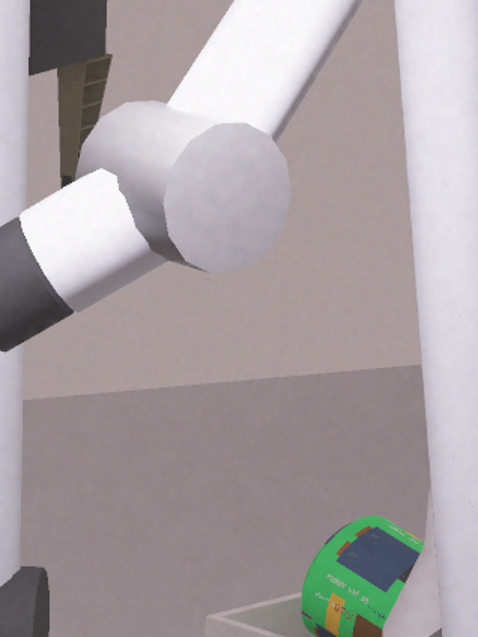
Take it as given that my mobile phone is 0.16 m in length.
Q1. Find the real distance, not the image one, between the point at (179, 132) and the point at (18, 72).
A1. 0.46 m

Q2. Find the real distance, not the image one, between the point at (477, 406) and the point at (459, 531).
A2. 0.07 m

